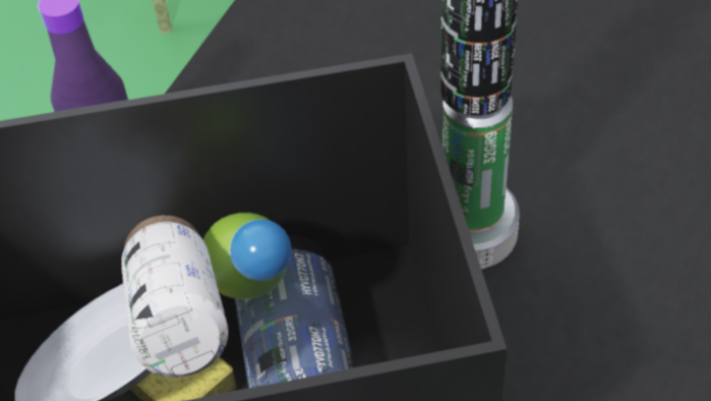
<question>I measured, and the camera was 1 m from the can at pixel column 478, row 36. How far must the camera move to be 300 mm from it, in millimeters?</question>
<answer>700 mm</answer>
